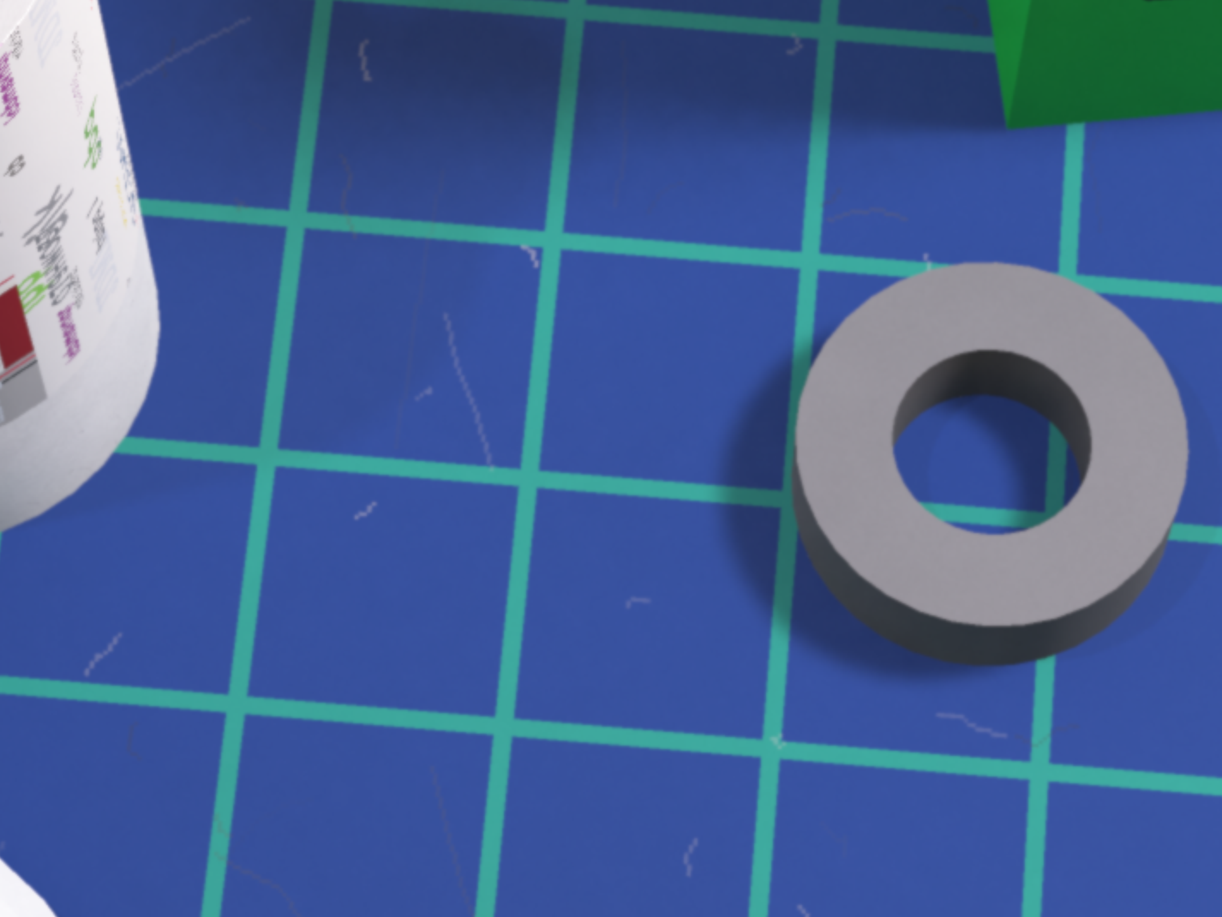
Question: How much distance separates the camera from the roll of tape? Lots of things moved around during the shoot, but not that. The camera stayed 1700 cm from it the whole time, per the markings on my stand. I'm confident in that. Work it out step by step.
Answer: 1700 cm can't be right, so I'll go by the picture.
Physical size ≈ 6.2 cm
Opposite edges: (796, 438), (1182, 490)
Size in pixels = √((1182 - 796)² + (490 - 438)²) = 389 px
Focal length ≈ 4800 px
Depth = focal length · physical size / size in pixels = 4800 · 6.2 / 389 = 76.5 cm
